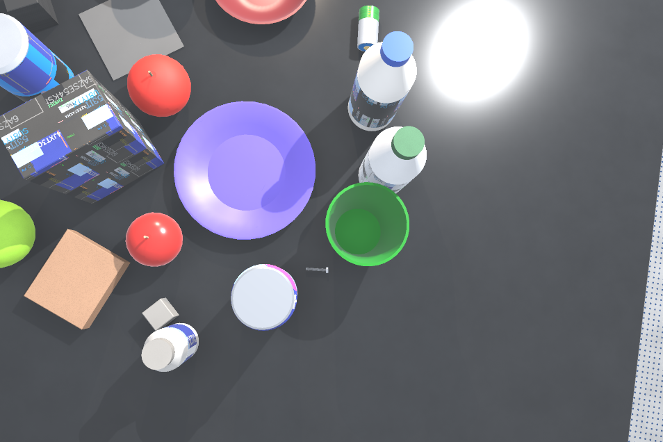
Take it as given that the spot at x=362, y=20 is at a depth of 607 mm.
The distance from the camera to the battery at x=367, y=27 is 603 mm.
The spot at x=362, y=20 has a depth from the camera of 607 mm.
